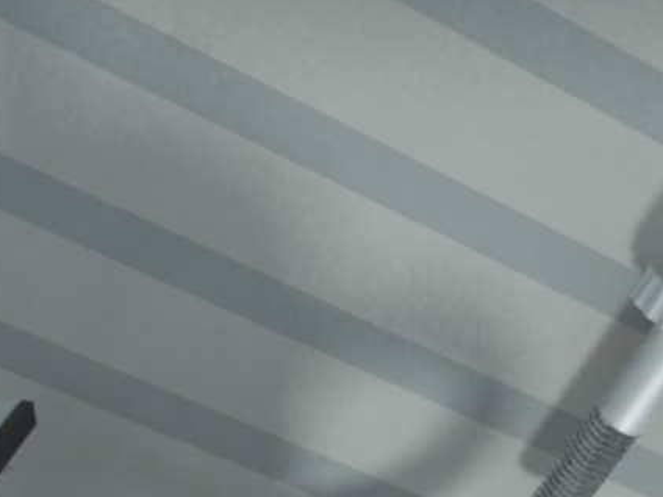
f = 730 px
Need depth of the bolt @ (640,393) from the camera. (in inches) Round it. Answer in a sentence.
The range from the camera to the bolt @ (640,393) is 4 inches.

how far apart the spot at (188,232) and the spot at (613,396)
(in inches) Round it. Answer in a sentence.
The distance from the spot at (188,232) to the spot at (613,396) is 3 inches.

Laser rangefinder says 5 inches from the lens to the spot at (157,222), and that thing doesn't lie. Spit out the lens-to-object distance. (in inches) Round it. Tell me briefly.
The spot at (157,222) is at a depth of 5 inches.

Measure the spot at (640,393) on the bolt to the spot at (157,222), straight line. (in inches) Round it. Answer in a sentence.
Going straight from the spot at (640,393) on the bolt to the spot at (157,222) covers 3 inches.

